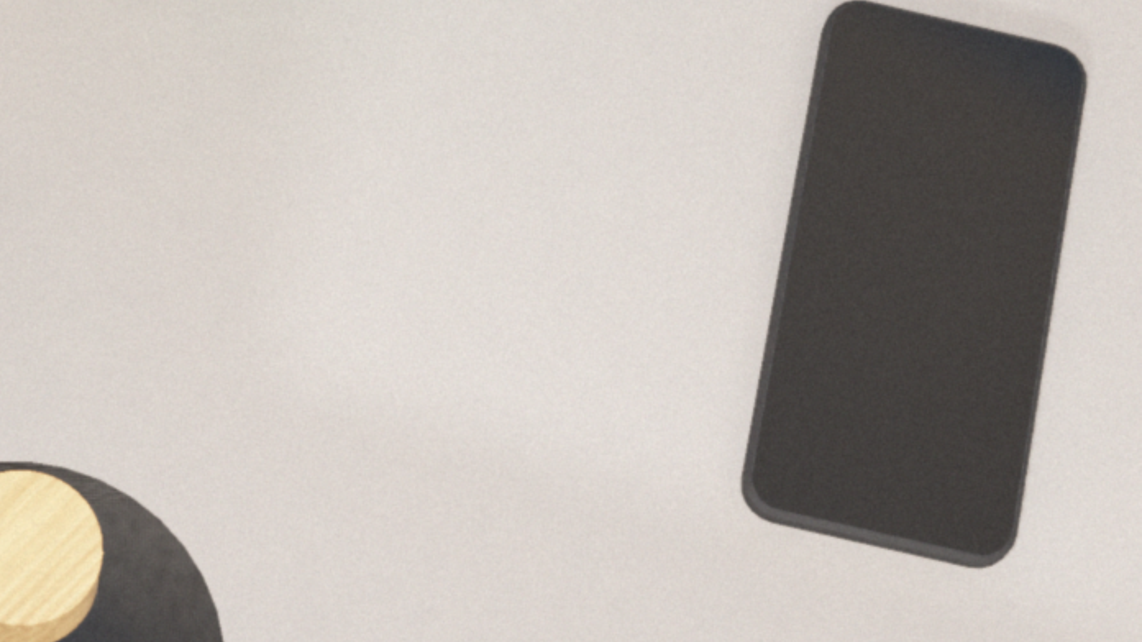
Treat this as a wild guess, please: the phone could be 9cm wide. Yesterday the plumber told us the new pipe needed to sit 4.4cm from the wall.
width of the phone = 8cm.
